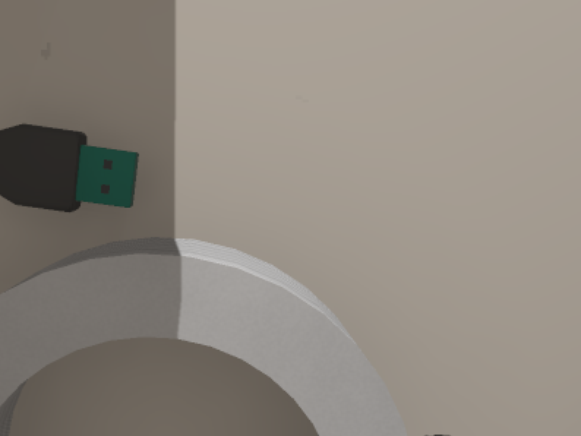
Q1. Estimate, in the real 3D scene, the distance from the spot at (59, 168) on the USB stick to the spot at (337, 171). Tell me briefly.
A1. Estimated: 61 mm.

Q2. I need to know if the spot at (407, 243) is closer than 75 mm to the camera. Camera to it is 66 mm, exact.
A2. yes

